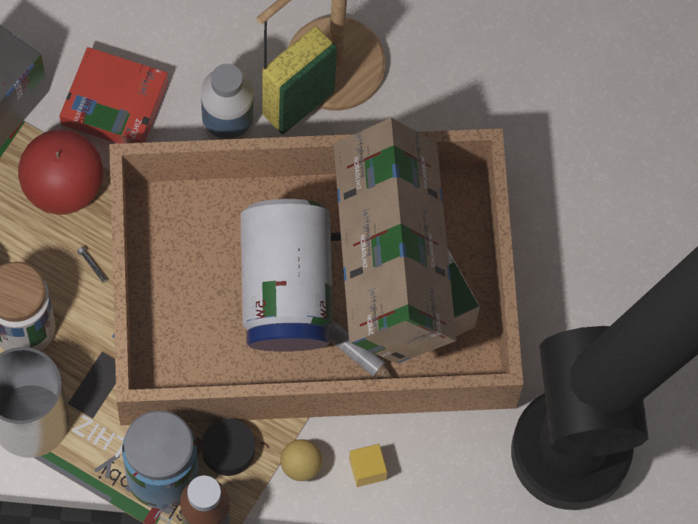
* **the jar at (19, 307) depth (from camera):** 252 centimeters.
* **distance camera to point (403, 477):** 260 centimeters.
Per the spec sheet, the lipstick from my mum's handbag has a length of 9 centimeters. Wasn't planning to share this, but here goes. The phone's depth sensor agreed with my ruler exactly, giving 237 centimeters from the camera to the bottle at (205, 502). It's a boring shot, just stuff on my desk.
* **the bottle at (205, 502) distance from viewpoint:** 237 centimeters.
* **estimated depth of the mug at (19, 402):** 250 centimeters.
